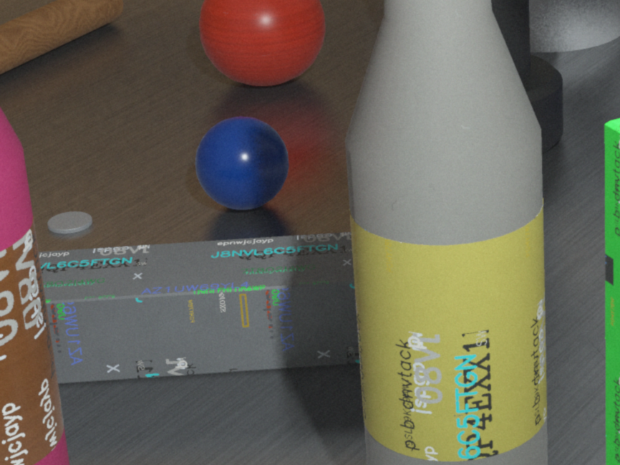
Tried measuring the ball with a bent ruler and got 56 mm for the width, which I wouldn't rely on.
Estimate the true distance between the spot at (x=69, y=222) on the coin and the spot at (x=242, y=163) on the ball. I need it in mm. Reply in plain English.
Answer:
Roughly 86 millimeters in a straight line.
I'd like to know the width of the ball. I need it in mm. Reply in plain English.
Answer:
Looks like 42 millimeters.
